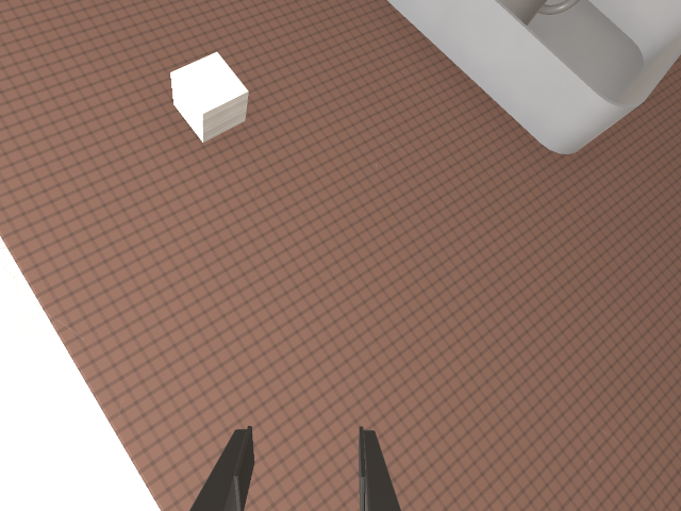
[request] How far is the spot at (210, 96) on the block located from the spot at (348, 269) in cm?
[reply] About 17.9 centimetres
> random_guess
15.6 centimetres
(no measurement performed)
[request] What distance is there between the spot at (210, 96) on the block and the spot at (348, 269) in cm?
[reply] About 17.9 centimetres
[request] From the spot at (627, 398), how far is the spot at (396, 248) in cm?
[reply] About 25.1 centimetres
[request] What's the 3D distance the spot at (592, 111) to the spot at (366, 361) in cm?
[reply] About 31.3 centimetres
